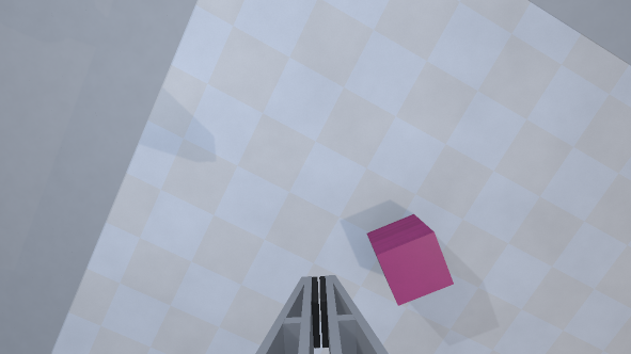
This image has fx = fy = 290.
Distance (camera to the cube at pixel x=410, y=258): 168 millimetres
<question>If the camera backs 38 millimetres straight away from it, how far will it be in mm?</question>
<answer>206</answer>
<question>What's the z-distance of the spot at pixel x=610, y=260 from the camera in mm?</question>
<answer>205</answer>
